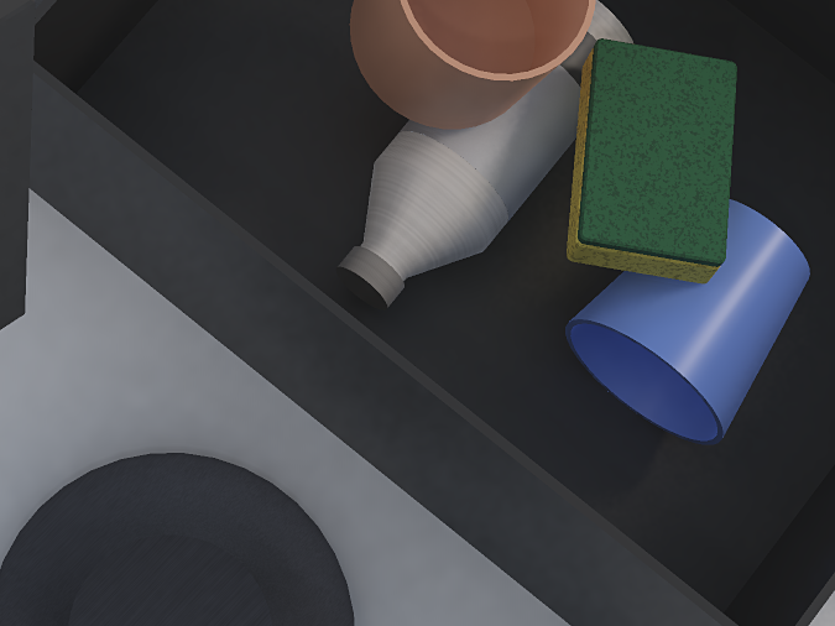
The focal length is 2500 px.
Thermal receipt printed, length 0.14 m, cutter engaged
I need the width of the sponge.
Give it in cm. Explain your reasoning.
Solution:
Depth ~ 111.0 cm
Endpoints: (576, 154), (730, 167)
Size in pixels = sqrt((730 - 576)**2 + (167 - 154)**2) = 155 px
Actual size = depth * size in pixels / focal length = 111.0 * 155 / 2500 = 6.9 cm
